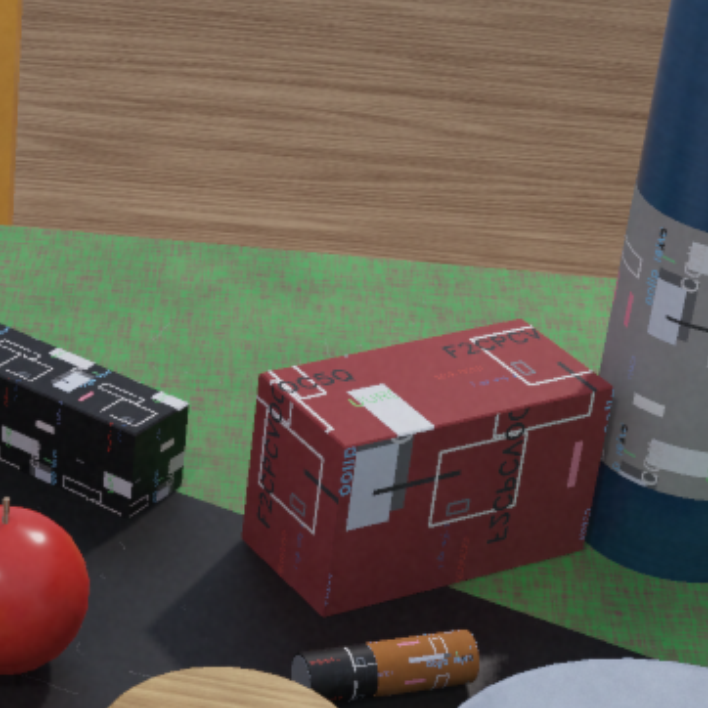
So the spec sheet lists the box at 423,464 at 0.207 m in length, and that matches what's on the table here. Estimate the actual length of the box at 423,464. 0.207 m.
